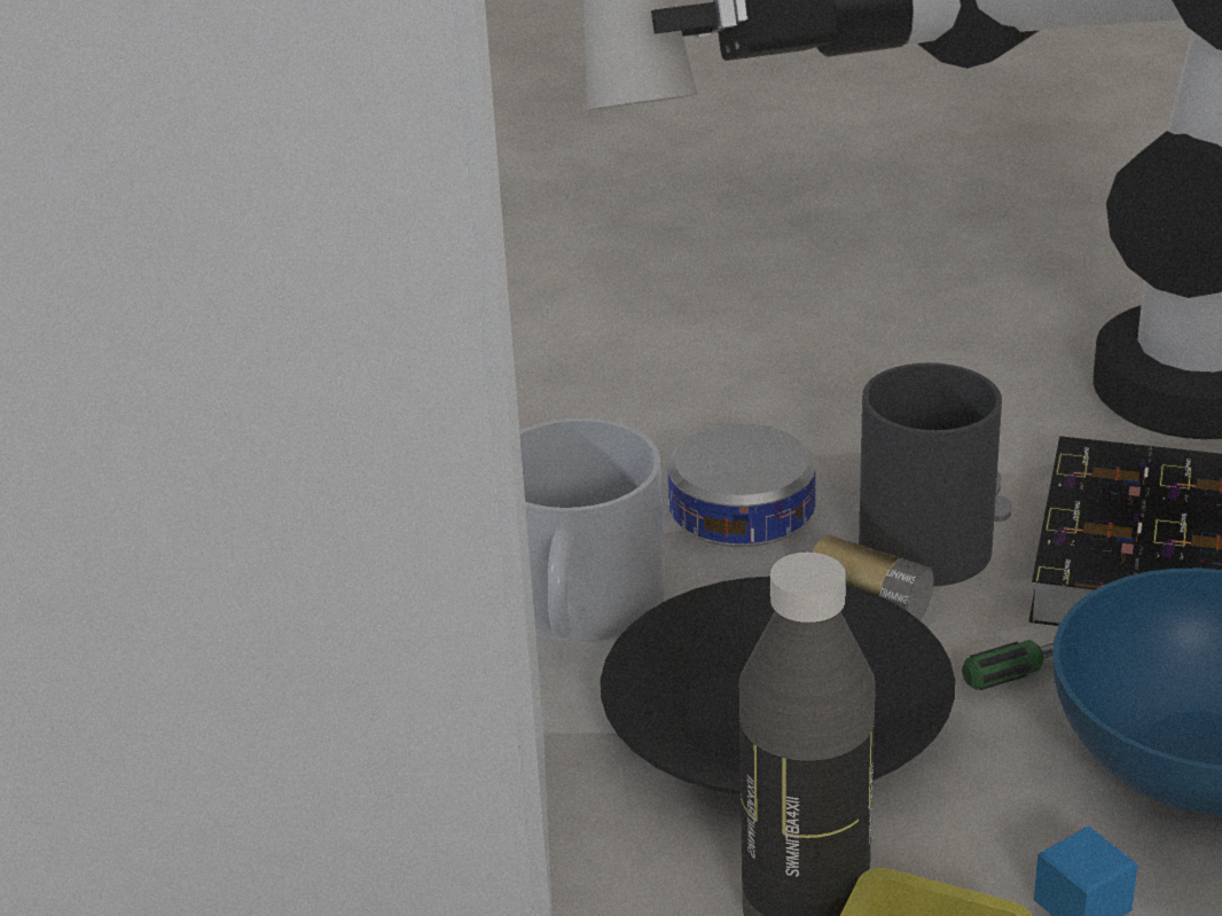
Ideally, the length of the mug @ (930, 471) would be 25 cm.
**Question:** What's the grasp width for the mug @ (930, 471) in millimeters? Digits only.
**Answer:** 73

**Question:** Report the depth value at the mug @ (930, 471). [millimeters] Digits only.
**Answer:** 1078

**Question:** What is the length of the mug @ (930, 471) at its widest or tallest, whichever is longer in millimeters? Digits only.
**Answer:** 113

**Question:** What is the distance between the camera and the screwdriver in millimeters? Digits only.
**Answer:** 1035

